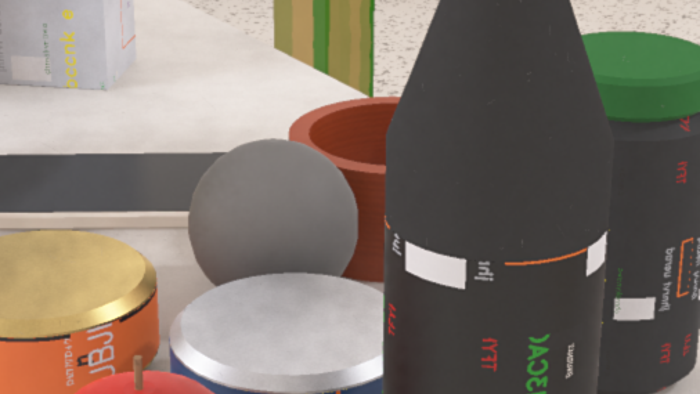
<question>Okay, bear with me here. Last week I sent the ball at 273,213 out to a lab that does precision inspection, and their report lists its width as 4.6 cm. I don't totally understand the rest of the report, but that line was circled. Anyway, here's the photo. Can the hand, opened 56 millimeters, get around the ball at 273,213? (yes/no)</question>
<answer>yes</answer>
